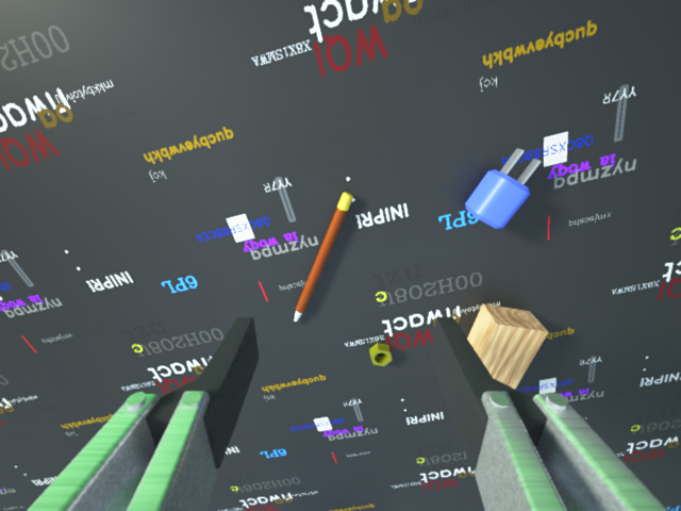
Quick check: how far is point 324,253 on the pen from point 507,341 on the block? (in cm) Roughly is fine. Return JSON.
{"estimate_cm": 15}
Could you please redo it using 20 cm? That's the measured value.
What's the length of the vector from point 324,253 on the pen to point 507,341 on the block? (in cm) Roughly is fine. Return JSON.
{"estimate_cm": 20}
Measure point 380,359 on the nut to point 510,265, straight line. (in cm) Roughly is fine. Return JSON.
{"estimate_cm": 17}
